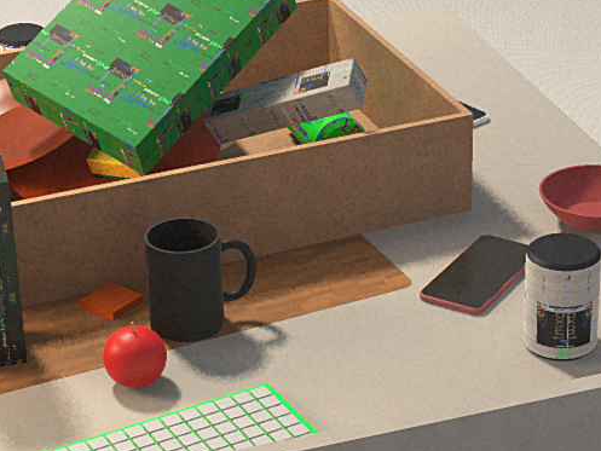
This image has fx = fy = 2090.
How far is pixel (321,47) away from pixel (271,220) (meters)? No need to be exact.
0.5
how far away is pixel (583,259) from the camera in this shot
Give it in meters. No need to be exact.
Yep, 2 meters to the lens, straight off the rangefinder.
2
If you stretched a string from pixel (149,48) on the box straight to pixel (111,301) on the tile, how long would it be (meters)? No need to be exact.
0.3
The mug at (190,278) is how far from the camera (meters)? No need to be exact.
2.1
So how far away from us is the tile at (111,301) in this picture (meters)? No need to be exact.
2.1
